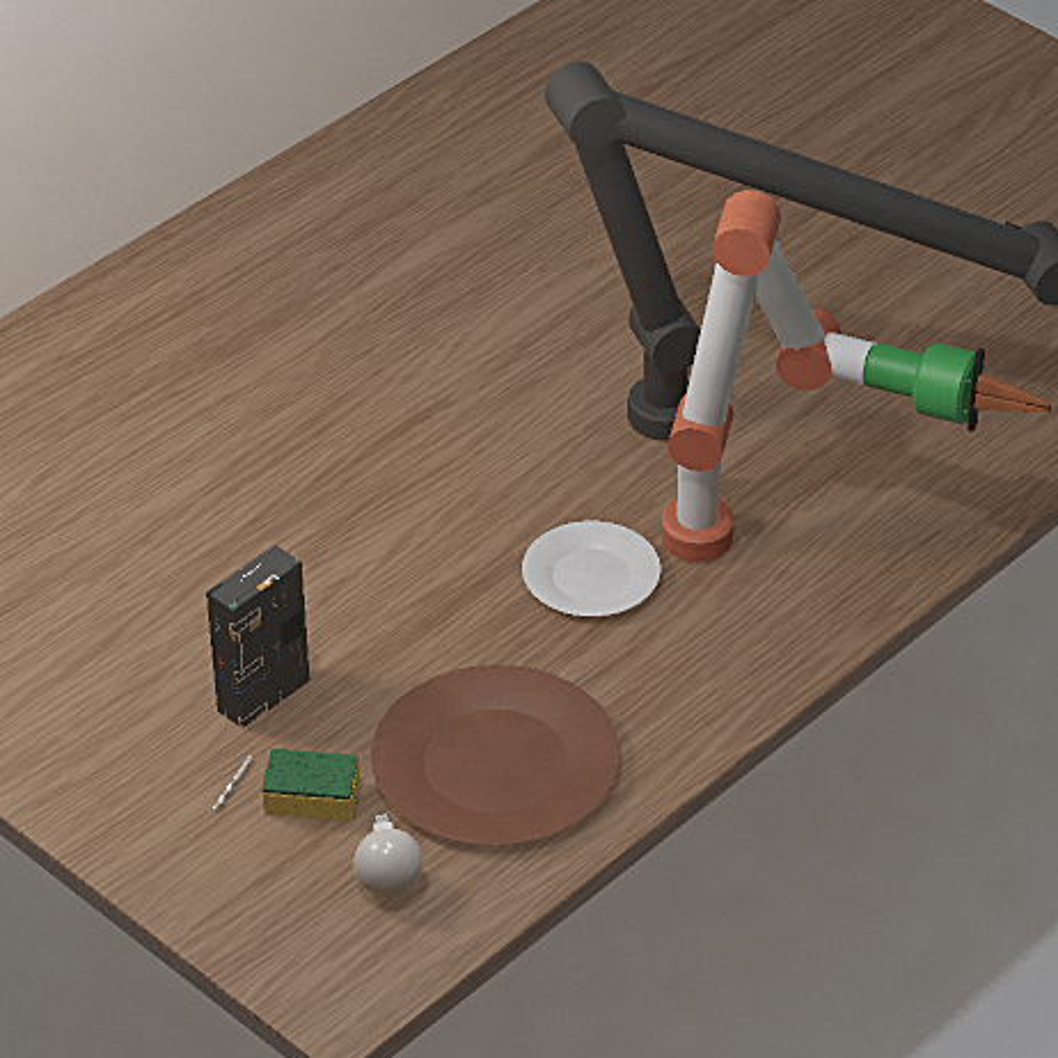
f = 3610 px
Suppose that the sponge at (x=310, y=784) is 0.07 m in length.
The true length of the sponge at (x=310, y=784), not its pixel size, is 0.07 m.
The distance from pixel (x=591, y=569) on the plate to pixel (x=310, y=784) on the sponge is 0.34 m.
